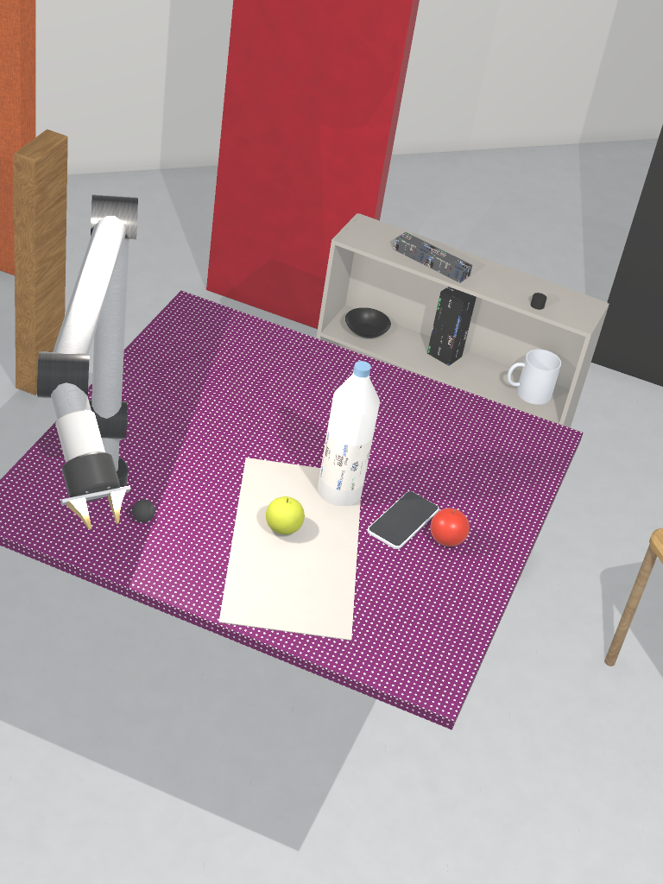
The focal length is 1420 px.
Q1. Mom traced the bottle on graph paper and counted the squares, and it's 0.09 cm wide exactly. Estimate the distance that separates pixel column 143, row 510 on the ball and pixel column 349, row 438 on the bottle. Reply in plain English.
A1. That's roughly 0.41 metres.

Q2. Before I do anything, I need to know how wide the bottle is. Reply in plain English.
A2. It looks closer to 0.09 metres, so I'd double-check that 0.09 cm.

